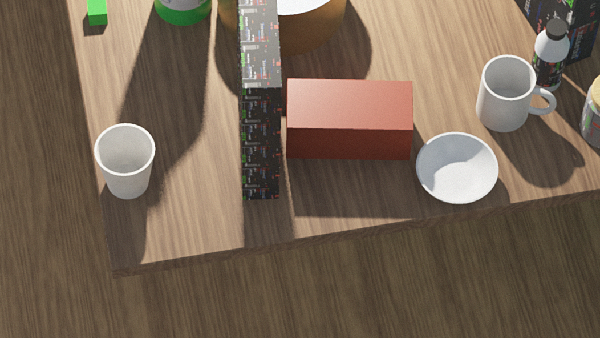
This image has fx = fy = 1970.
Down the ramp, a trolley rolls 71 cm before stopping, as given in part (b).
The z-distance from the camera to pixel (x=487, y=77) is 287 cm.
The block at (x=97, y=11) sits 294 cm from the camera.
